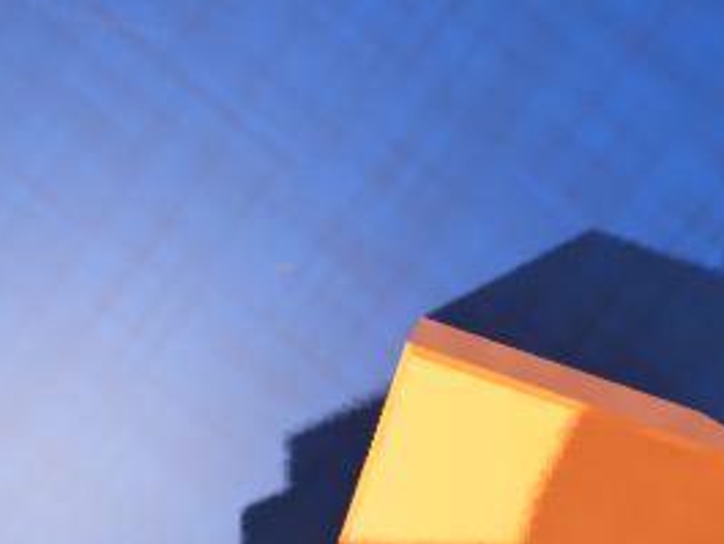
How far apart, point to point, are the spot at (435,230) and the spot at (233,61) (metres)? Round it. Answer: 0.03 meters
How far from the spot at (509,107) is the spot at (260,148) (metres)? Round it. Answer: 0.03 meters
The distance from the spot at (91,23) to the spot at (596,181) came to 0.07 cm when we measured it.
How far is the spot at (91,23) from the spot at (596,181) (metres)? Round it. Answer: 0.07 cm can't be right. It looks like about 0.07 meters.
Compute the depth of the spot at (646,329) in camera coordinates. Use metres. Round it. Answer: 0.14 meters
